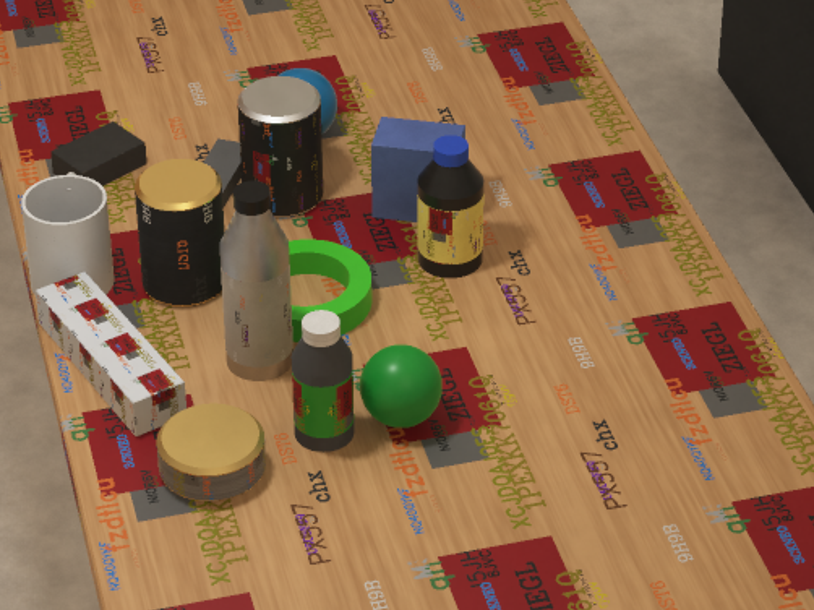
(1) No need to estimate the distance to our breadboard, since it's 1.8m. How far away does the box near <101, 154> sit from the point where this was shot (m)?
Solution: That's 2.3m.
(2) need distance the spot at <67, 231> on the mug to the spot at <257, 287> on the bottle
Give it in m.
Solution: ~0.2m
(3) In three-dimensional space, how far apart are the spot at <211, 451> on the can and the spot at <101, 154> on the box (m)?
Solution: Estimated: 0.4m.
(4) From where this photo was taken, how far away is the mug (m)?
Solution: Close to 2.1m.
